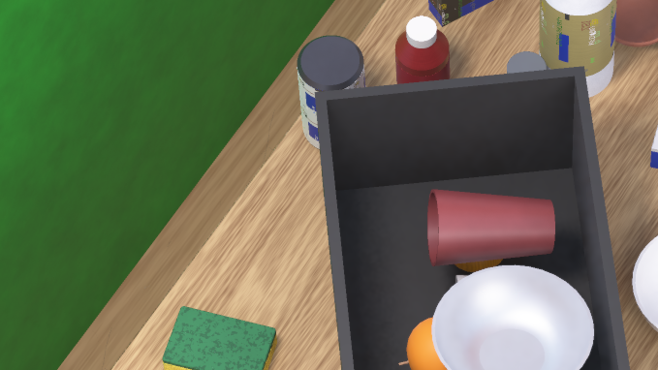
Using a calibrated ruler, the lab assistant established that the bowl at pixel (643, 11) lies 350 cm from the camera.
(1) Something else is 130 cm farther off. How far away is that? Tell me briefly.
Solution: That would be 480 cm.
